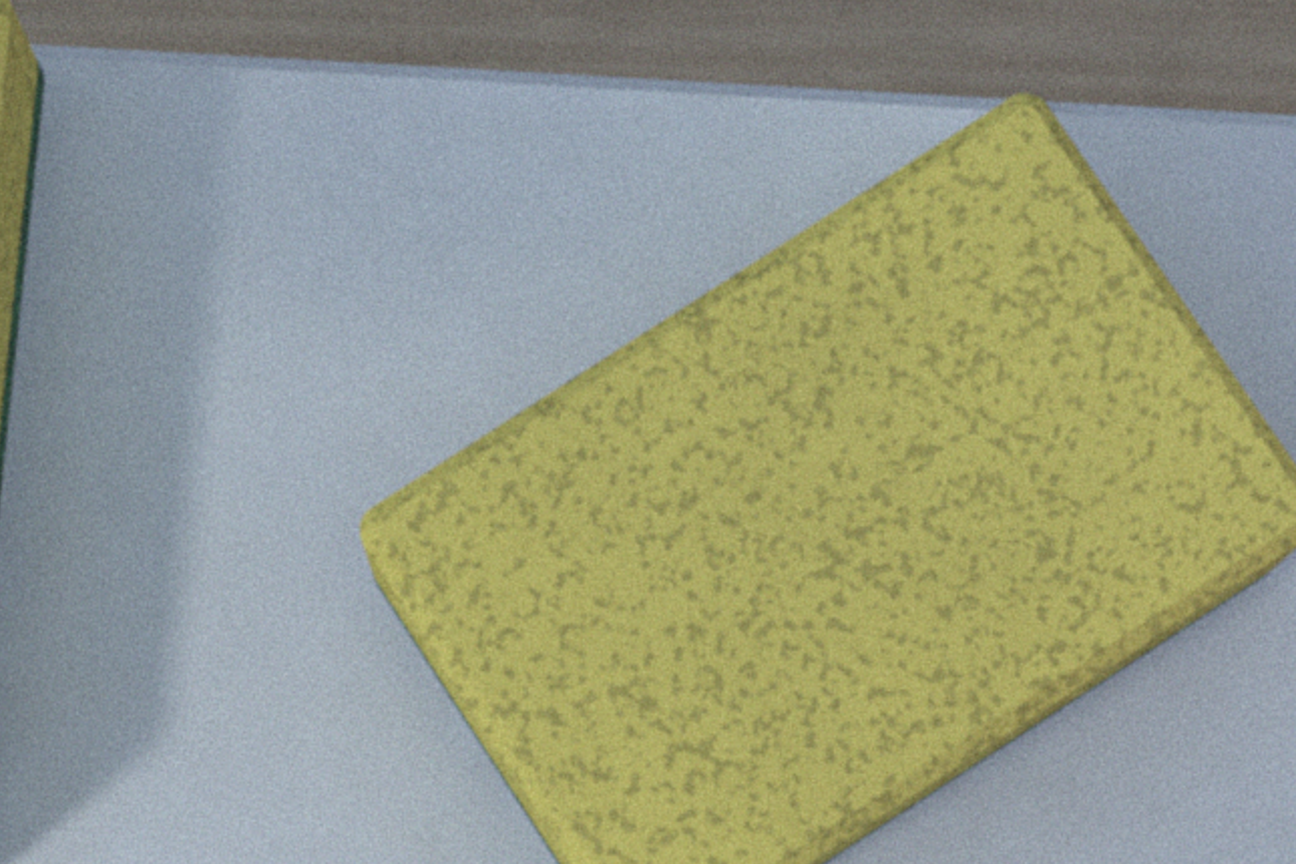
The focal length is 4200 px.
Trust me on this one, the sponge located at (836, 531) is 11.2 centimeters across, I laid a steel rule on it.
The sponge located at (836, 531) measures 11.2 centimeters across.
